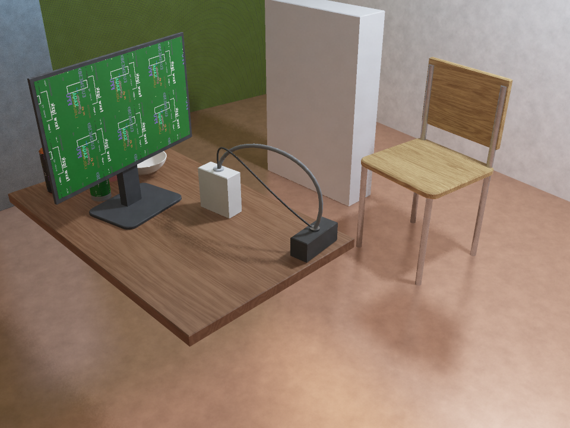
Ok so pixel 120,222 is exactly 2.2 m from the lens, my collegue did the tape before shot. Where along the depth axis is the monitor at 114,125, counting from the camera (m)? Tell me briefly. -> The depth is 2.11 m.
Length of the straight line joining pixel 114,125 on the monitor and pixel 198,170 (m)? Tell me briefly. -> I get 0.34 m.
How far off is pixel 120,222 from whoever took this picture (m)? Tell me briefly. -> 2.2 m from the camera.
